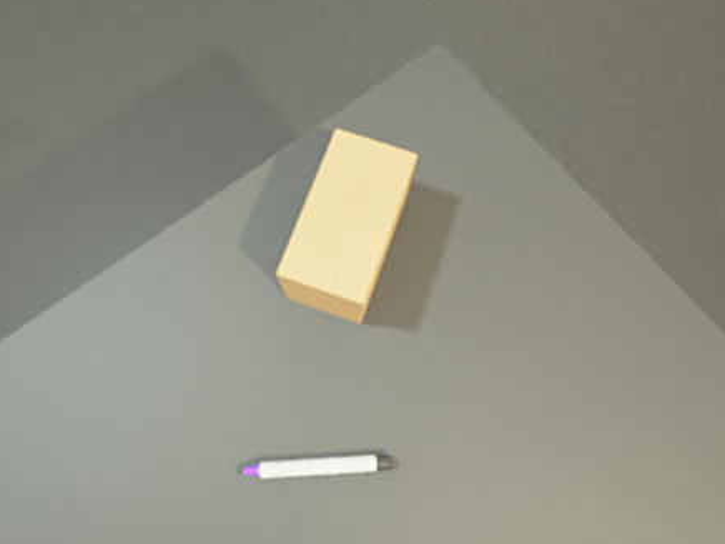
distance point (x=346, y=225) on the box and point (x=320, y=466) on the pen About 18 centimetres, straight-line.
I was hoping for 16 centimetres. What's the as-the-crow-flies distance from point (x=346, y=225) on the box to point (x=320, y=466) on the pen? Somewhere around 18 centimetres.
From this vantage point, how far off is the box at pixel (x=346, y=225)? Estimated at 35.4 centimetres.
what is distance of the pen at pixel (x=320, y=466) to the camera Around 35.2 centimetres.
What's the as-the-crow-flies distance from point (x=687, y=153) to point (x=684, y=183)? Close to 10.1 centimetres.
